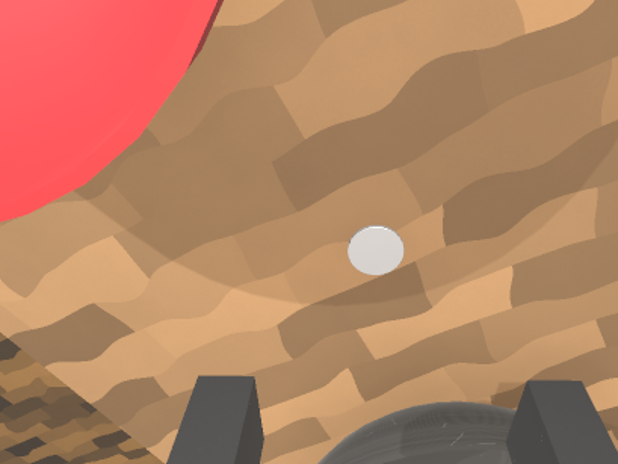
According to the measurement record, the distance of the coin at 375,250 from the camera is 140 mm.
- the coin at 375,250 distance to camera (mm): 140
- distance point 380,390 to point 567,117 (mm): 113
